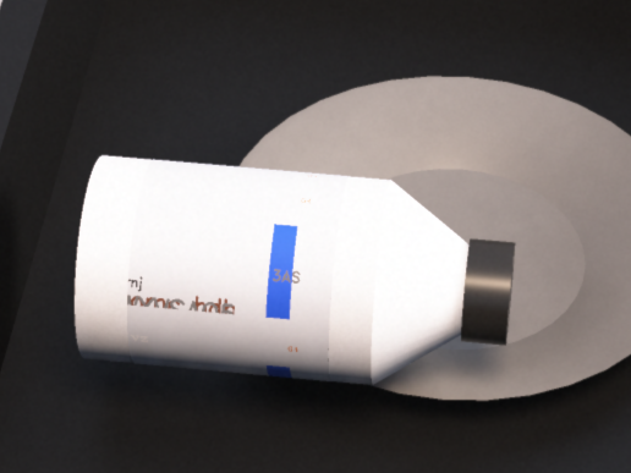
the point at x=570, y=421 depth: 82.5 cm
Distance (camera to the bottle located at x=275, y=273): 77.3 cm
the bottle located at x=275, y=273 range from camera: 77.3 cm
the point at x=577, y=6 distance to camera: 97 cm
